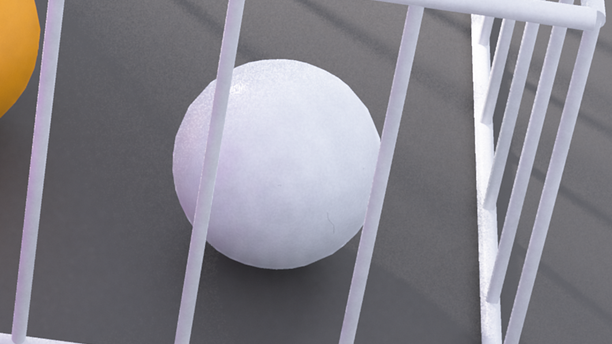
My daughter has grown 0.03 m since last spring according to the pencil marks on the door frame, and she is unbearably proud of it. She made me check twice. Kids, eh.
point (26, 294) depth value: 0.77 m
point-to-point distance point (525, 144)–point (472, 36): 0.16 m
